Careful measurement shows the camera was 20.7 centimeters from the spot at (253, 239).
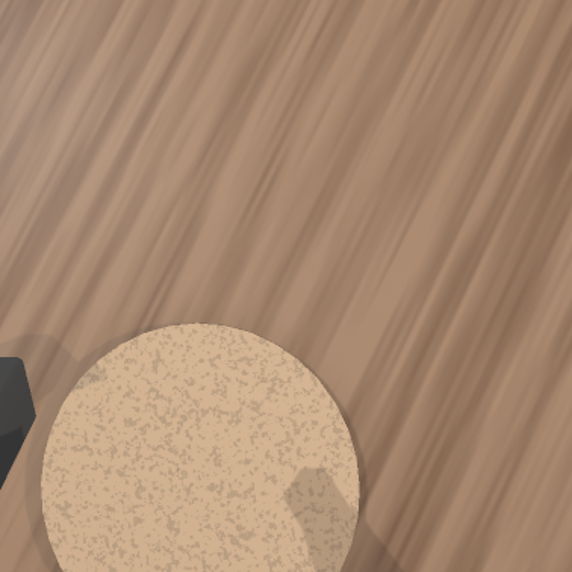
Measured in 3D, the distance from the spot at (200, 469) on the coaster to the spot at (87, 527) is 4.4 centimeters.
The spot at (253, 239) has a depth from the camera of 20.7 centimeters.
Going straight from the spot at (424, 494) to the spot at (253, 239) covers 10.5 centimeters.
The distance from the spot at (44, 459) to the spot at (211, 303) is 8 centimeters.
